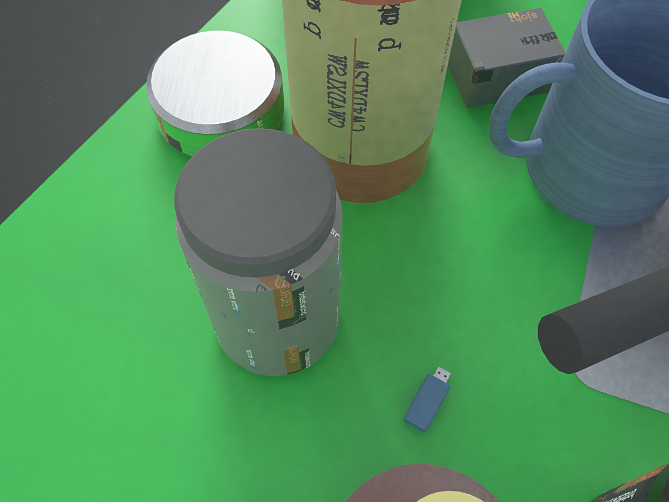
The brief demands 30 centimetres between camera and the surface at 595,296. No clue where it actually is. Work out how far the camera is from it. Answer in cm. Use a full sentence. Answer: In camera coordinates, the surface at 595,296 has a depth of 24.3 centimetres.
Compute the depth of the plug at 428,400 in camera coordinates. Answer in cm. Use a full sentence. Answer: The distance between the lens and the plug at 428,400 is 35.8 centimetres.
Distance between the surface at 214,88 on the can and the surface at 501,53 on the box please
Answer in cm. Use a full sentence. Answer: As the crow flies, the surface at 214,88 on the can to the surface at 501,53 on the box is 18.3 centimetres.
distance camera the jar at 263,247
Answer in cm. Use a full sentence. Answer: The jar at 263,247 is at a depth of 25.7 centimetres.
